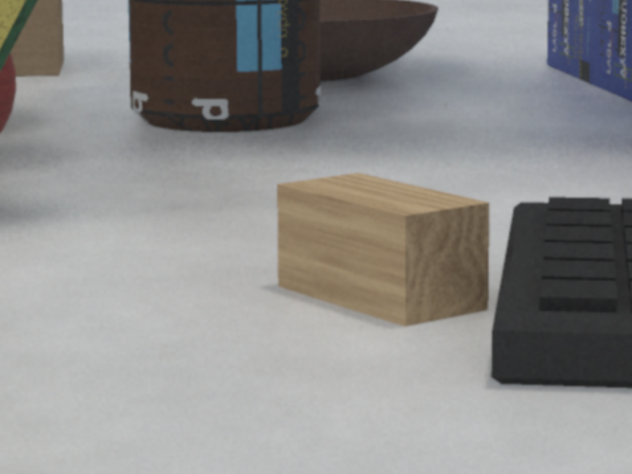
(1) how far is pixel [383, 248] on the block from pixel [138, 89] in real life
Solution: 304 millimeters
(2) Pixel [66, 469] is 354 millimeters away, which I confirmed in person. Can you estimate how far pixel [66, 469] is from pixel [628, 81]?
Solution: 495 millimeters
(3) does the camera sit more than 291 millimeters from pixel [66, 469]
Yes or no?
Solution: yes
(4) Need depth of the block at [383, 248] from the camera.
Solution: 453 millimeters
